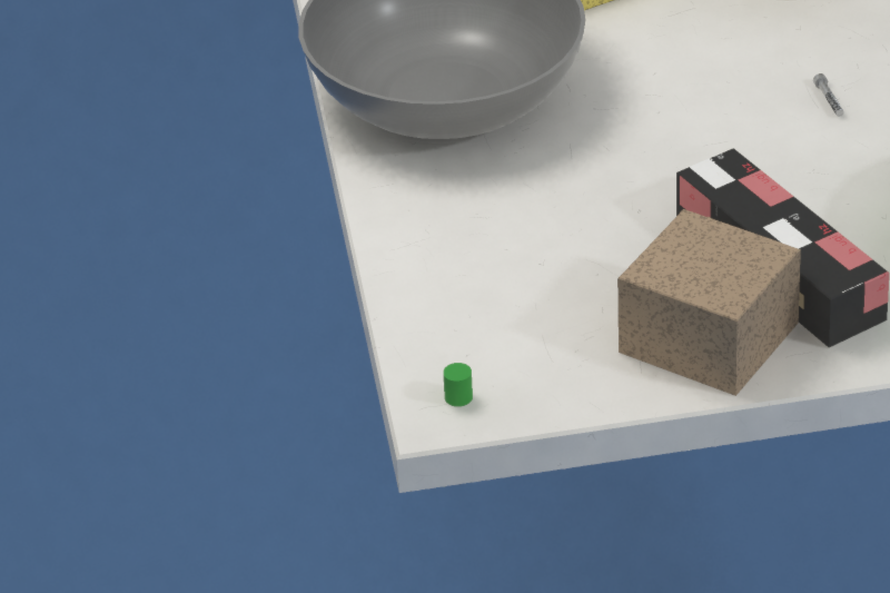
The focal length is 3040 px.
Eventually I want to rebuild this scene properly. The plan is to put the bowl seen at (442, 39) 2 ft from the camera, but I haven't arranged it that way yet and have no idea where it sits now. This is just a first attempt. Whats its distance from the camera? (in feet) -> roughly 6.9 ft
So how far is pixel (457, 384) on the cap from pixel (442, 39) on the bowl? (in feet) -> roughly 1.2 ft
